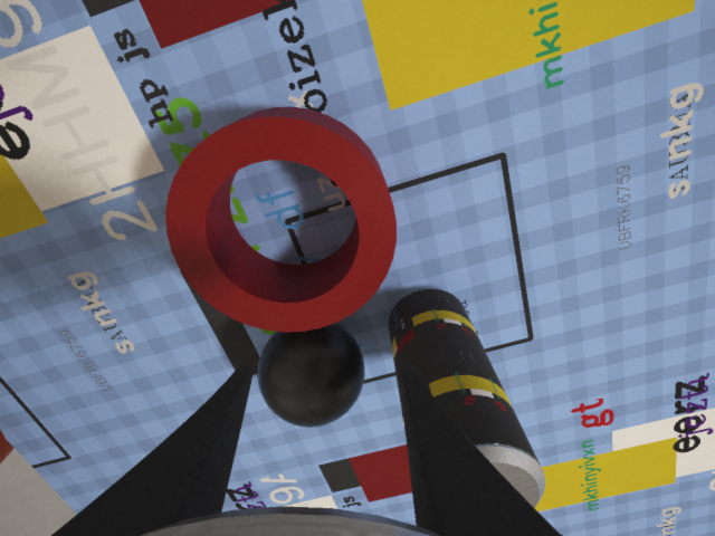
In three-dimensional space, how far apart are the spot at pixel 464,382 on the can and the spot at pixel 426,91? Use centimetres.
15.2cm
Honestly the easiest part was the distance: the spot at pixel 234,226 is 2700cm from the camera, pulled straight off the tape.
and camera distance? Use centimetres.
That 2700cm doesn't fit this picture. I'd estimate 25.4cm.
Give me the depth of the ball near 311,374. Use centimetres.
23.2cm
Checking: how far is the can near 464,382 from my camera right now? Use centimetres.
19.3cm
